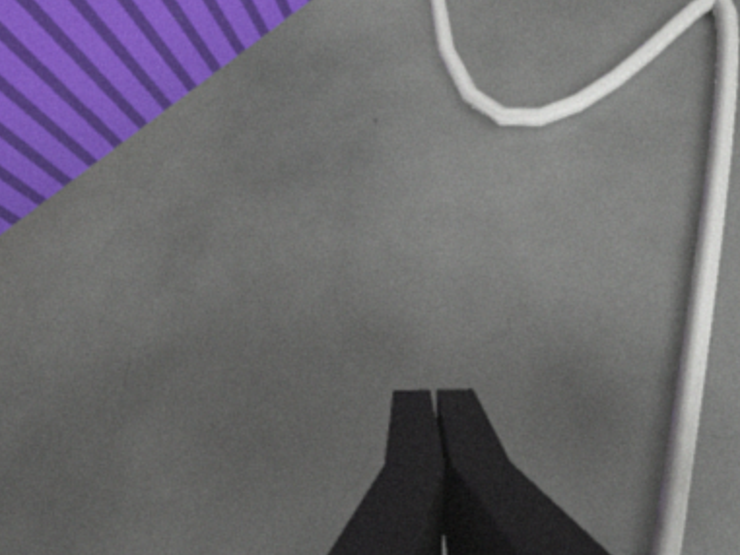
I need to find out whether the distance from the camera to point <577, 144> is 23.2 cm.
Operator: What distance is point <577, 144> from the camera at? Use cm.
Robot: 17.4 cm
